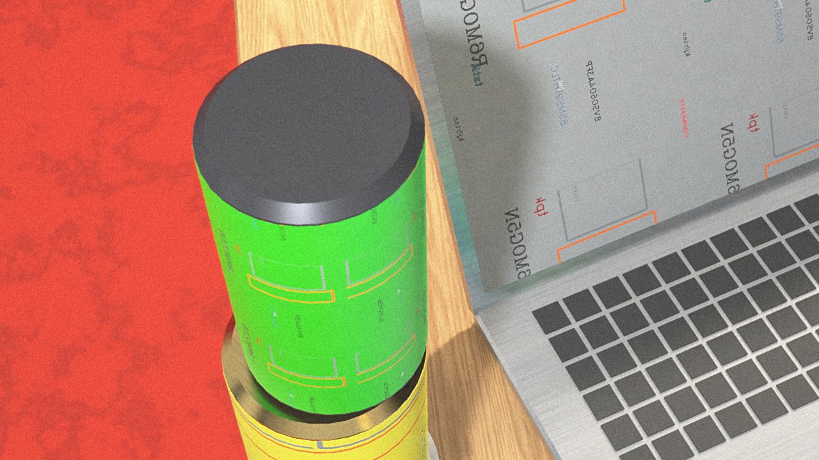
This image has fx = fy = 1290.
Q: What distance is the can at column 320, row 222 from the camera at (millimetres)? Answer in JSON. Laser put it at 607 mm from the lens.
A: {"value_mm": 607}
